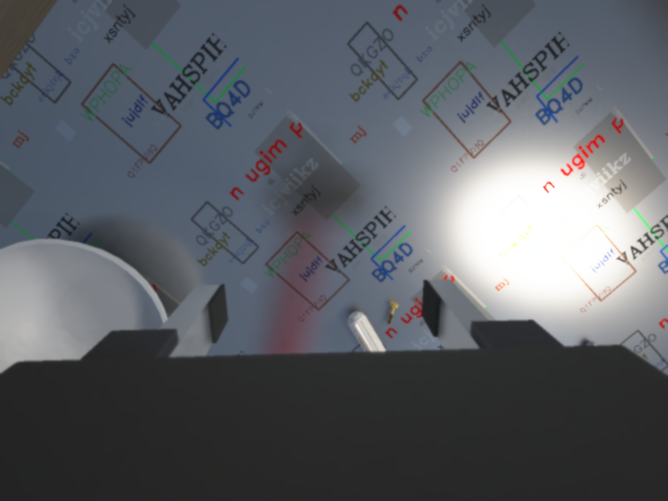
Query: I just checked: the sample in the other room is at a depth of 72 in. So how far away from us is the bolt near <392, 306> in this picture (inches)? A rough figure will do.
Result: approx. 12 in
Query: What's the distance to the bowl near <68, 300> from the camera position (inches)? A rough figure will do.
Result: approx. 12 in
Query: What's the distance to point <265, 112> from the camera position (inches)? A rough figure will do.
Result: approx. 11 in
